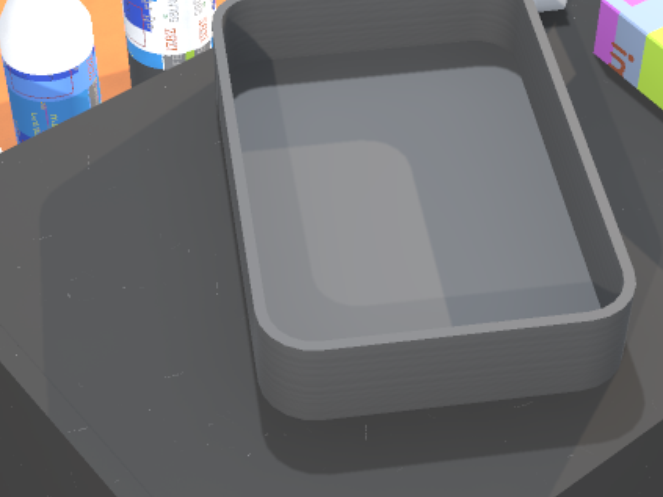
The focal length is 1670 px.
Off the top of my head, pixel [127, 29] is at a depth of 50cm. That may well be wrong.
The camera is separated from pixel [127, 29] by 107cm.
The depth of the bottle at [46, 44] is 97cm.
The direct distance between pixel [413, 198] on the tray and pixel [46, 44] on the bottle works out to 40cm.
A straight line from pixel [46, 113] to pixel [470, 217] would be 44cm long.
